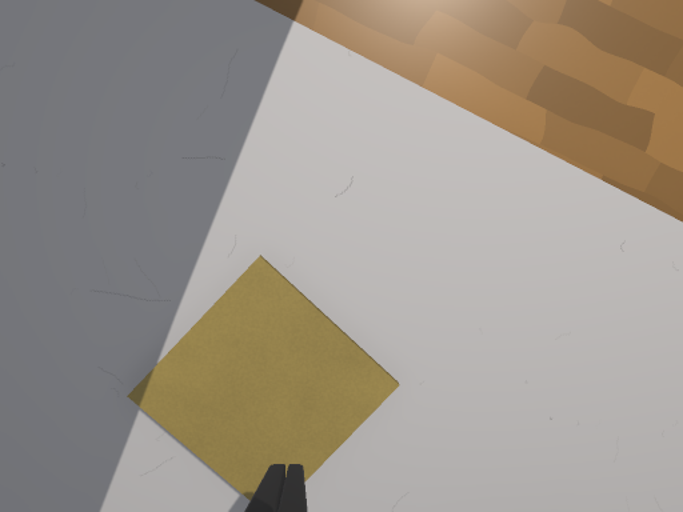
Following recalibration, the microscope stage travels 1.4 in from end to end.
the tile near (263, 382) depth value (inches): 5.6
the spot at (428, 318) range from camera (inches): 5.7
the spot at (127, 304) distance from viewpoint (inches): 5.5
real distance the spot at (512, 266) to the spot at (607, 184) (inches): 1.3
